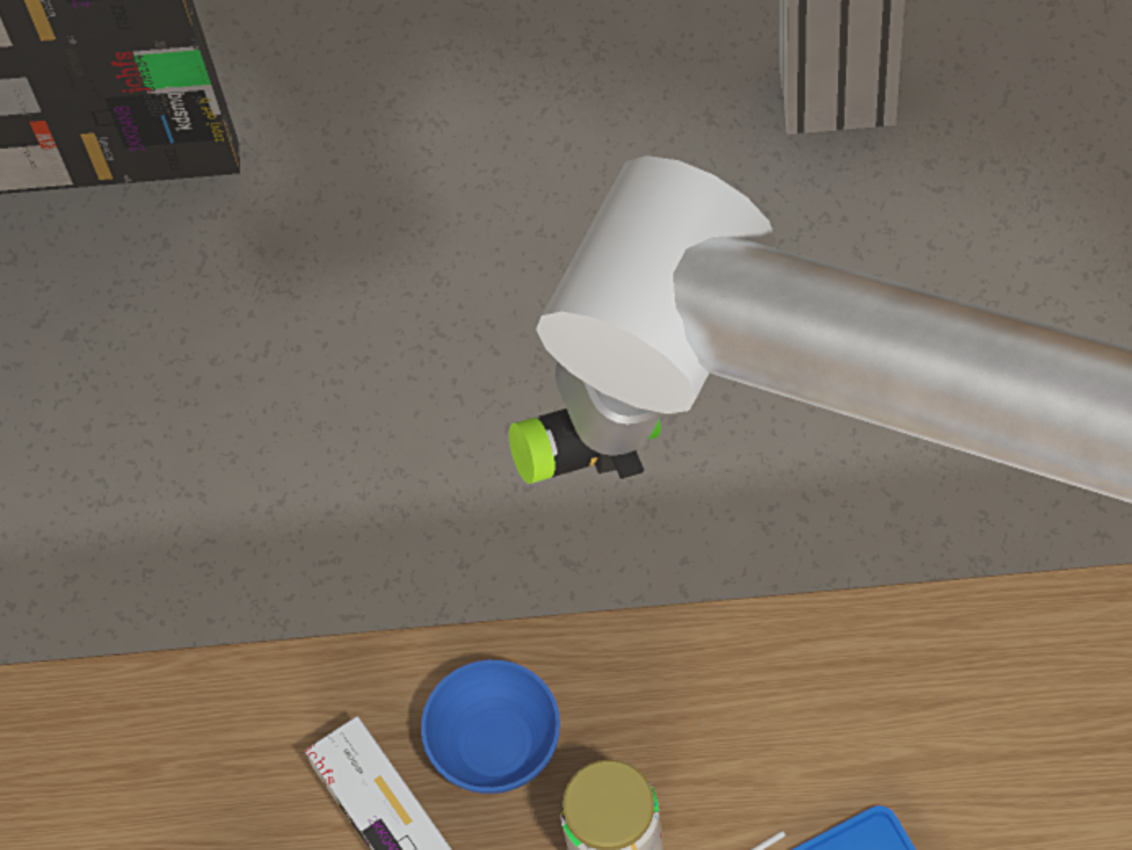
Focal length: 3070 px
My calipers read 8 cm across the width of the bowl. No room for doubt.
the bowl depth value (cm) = 181
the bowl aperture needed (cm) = 8
